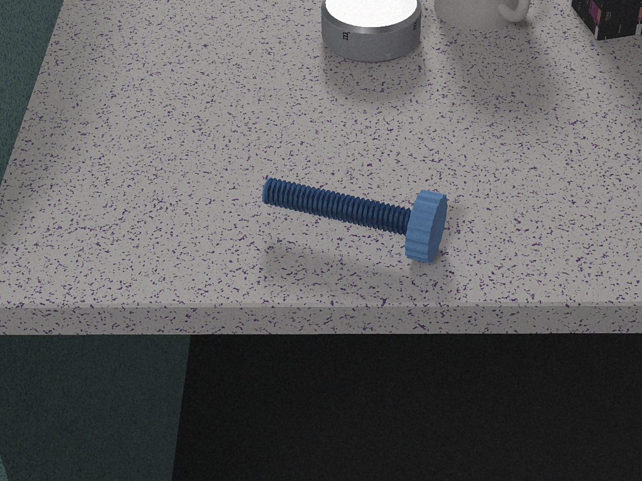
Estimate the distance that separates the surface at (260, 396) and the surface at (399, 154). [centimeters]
99.5
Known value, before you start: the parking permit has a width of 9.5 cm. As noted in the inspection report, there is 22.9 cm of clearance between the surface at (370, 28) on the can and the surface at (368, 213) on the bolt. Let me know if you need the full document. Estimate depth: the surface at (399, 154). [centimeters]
90.4
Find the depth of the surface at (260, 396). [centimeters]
183.9
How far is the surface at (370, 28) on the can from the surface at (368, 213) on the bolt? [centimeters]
22.9
